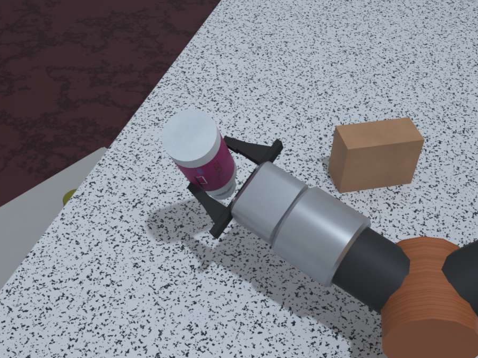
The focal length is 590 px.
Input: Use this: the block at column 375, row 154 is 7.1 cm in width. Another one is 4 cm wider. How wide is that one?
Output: 11.1 cm.
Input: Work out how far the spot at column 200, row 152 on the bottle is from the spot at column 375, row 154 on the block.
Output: 17 cm.
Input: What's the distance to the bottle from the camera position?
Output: 33.4 cm.
